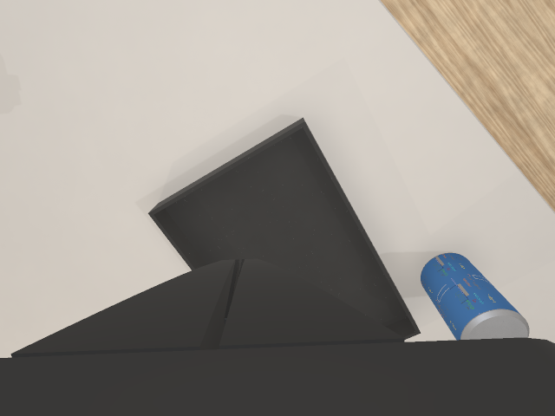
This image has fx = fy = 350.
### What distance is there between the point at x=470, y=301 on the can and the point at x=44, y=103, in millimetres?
507 mm

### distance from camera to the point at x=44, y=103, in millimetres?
394 mm

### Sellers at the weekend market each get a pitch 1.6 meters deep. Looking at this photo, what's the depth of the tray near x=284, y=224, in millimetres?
437 mm

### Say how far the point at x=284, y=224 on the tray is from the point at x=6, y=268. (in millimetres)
381 mm

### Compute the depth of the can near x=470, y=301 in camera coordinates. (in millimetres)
360 mm

